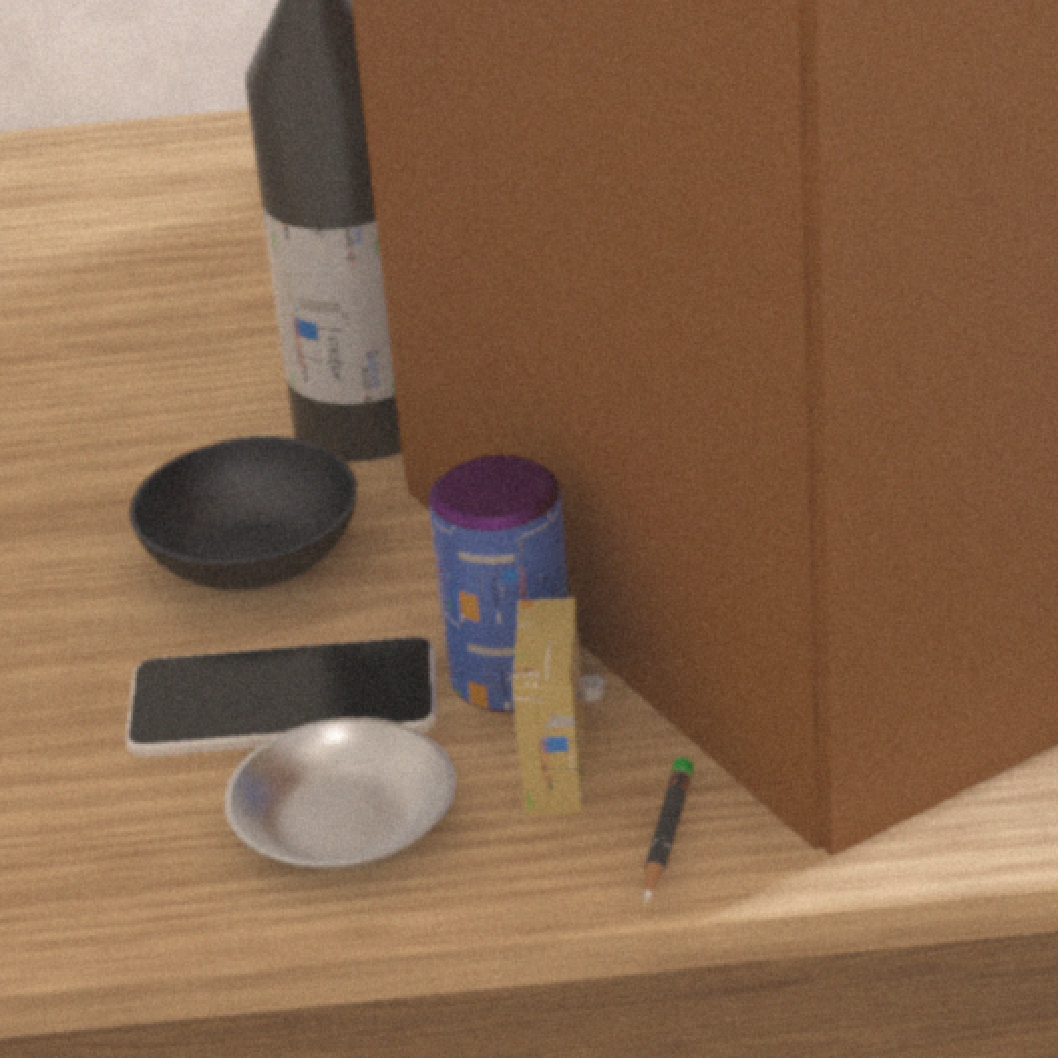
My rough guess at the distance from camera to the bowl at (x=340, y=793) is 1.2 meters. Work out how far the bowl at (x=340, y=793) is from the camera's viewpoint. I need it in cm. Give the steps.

True size ≈ 11.1 cm
Edges: (226, 793), (451, 793)
Size in pixels = 451 - 226 = 225 px
Focal length ≈ 2850 px
Distance from the camera = focal length · true size / size in pixels = 2850 · 11.1 / 225 = 140.6 cm
